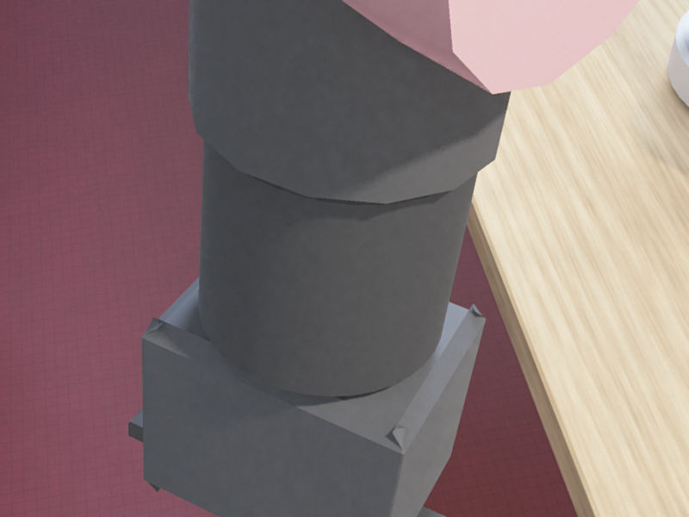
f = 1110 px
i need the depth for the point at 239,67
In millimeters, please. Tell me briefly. Along the camera's viewing axis, the point at 239,67 is 190 mm out.
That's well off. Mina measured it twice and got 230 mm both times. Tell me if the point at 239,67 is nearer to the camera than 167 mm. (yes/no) No
